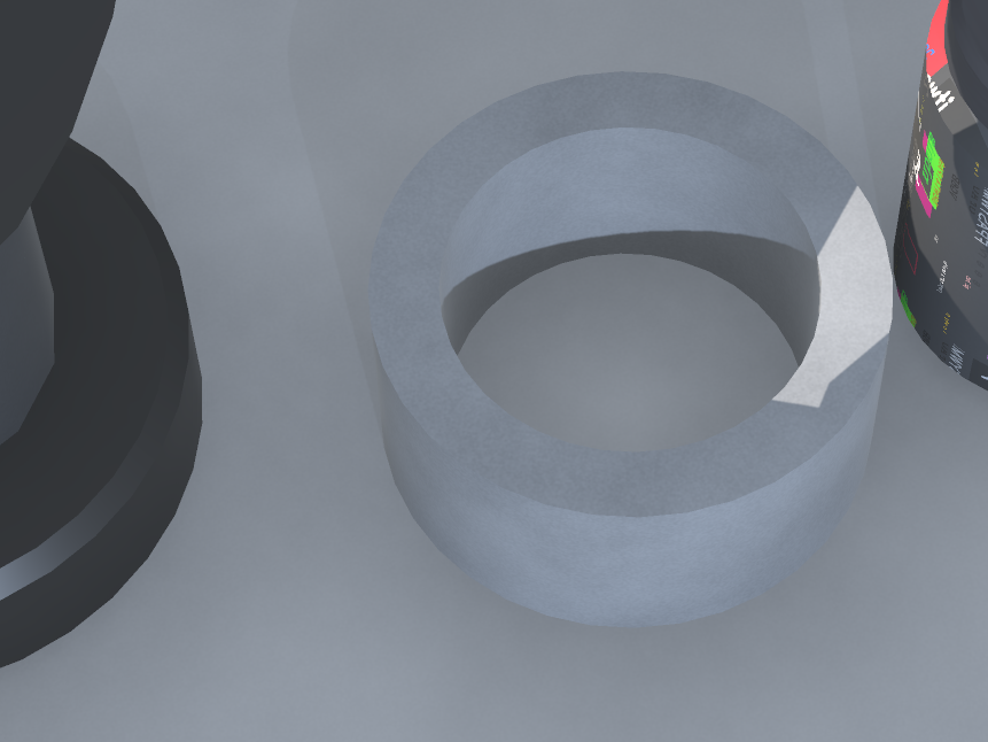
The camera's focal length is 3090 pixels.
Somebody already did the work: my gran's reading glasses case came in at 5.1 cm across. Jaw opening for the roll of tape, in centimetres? 10.1 cm
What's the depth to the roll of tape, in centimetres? 65.6 cm
